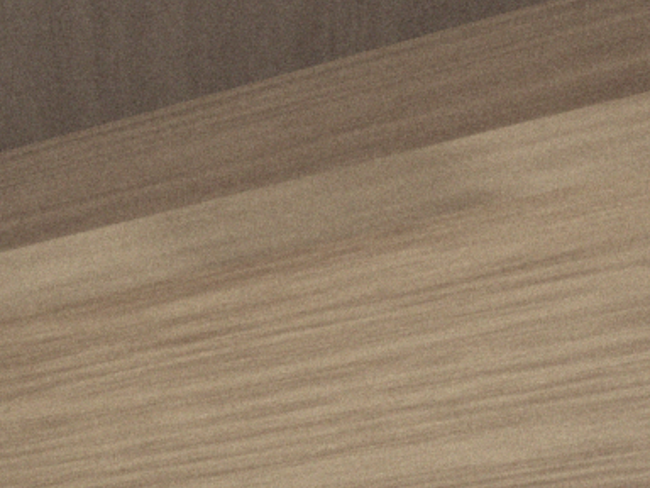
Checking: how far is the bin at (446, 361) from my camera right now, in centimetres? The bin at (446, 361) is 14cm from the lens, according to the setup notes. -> 14cm from the camera.
